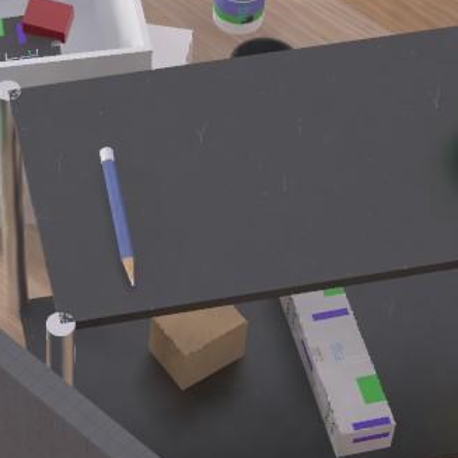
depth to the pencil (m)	1.38
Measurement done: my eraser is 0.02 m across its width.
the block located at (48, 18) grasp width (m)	0.04
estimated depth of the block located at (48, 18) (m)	1.69
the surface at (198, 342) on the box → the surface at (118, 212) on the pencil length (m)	0.26
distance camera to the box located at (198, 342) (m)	1.6
